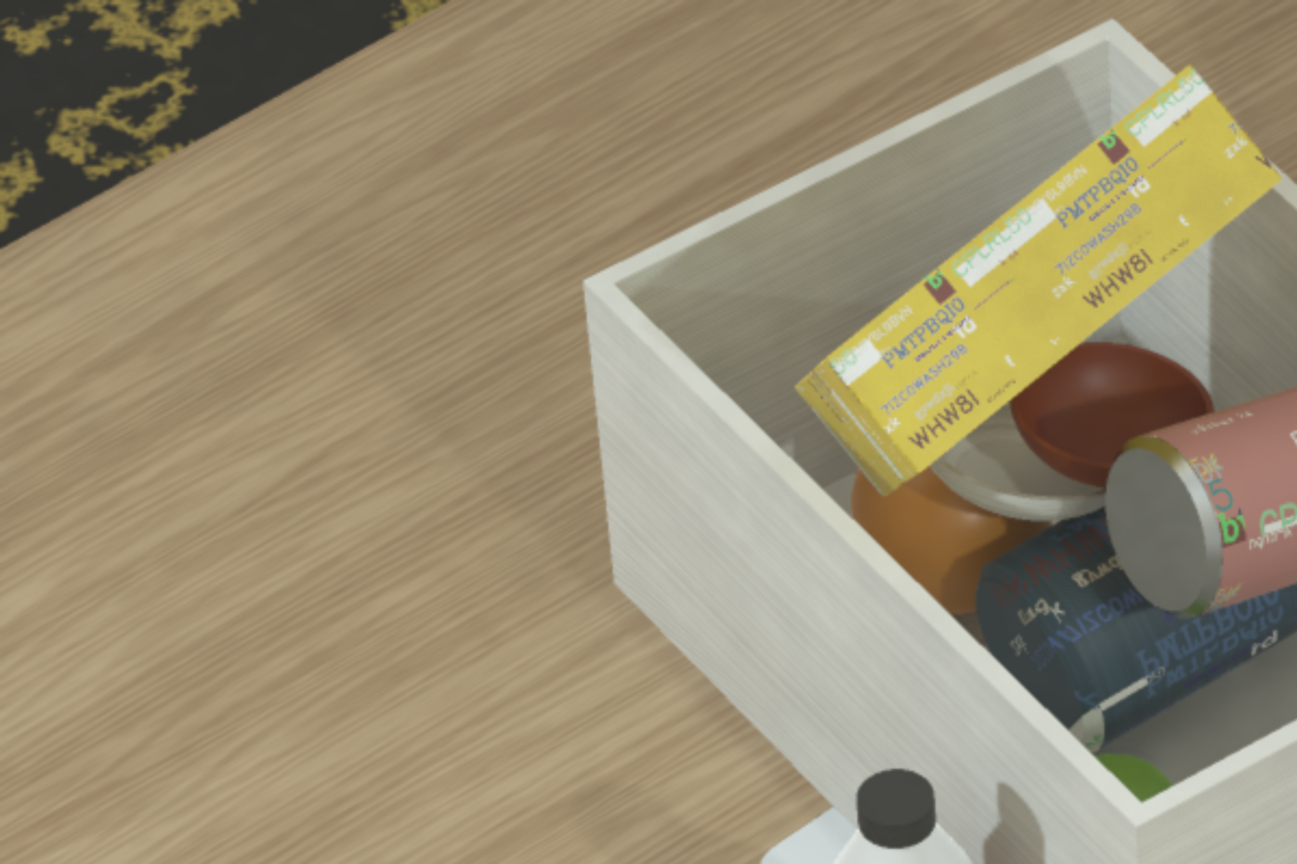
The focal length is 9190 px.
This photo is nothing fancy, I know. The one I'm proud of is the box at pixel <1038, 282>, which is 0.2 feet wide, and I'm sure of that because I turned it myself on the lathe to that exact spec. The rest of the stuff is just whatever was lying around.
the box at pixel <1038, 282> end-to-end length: 0.7 feet
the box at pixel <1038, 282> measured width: 0.2 feet
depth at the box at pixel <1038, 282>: 12.7 feet
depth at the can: 12.9 feet
